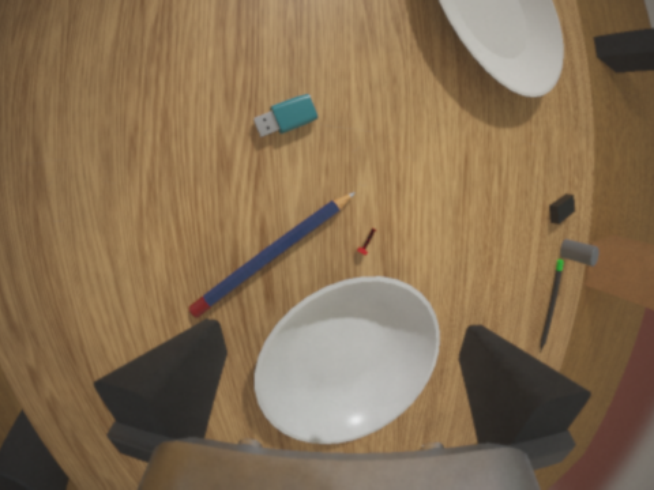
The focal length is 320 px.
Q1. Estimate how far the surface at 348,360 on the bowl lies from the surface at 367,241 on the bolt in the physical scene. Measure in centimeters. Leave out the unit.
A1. 9.2

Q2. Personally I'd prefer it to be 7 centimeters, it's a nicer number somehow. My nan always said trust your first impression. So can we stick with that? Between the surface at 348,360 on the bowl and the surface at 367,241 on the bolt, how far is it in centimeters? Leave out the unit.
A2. 9.2

